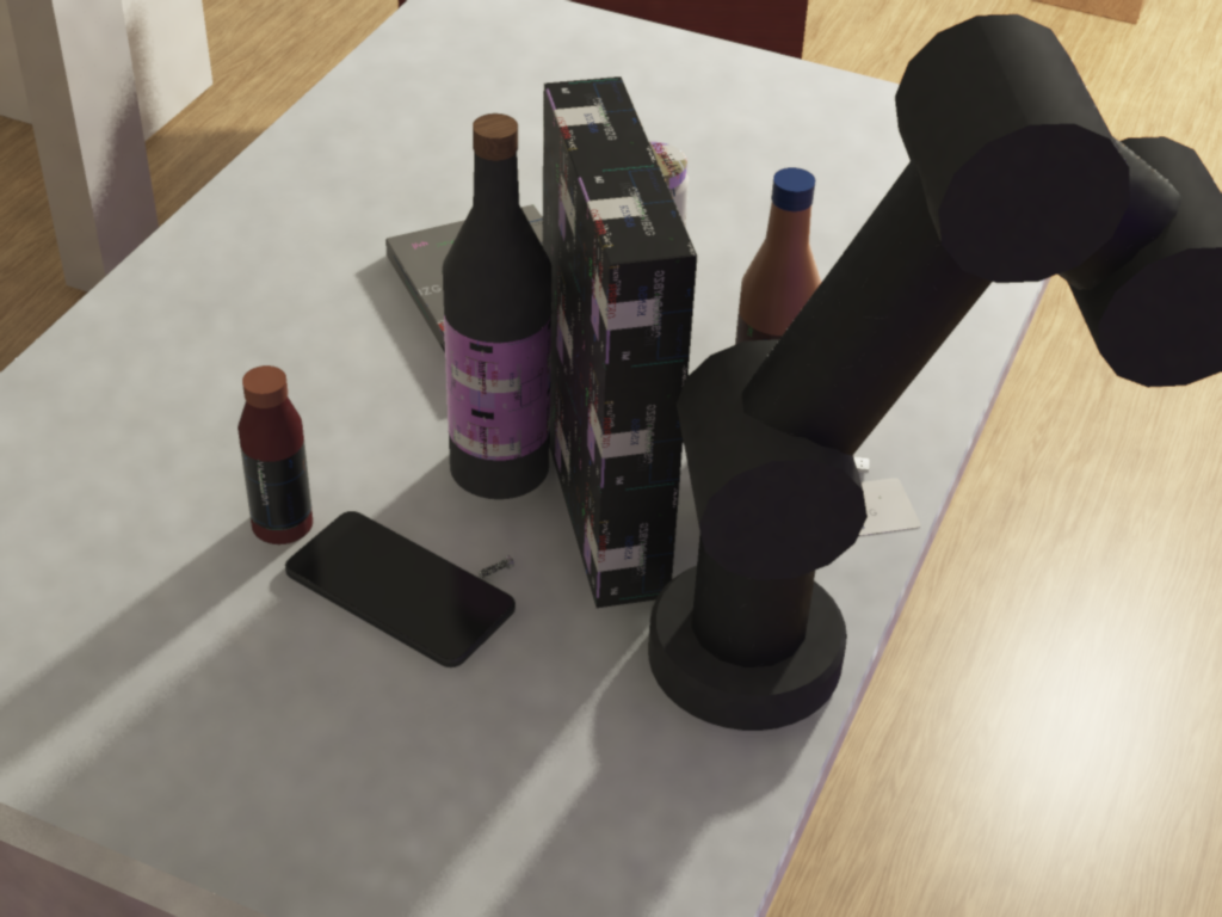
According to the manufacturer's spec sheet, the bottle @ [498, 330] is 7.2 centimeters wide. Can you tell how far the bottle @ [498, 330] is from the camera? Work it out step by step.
Real size = 7.2 cm (from the question)
Edges: (444, 306), (550, 306)
Size in pixels = 550 - 444 = 106 px
Focal length ~ 1830 px
Distance from the camera = focal length * real size / size in pixels = 1830 * 7.2 / 106 = 124.3 cm
